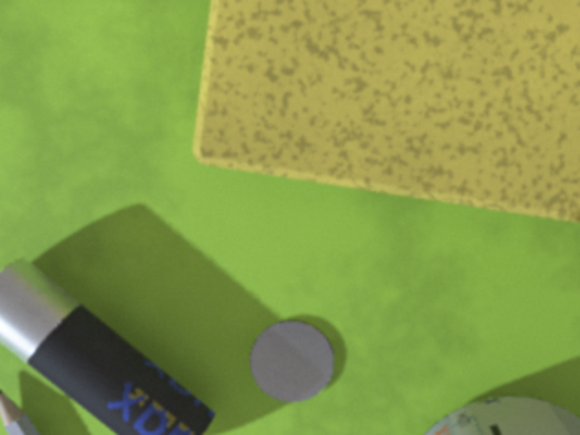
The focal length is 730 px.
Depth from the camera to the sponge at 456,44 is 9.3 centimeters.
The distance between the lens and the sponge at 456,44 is 9.3 centimeters.
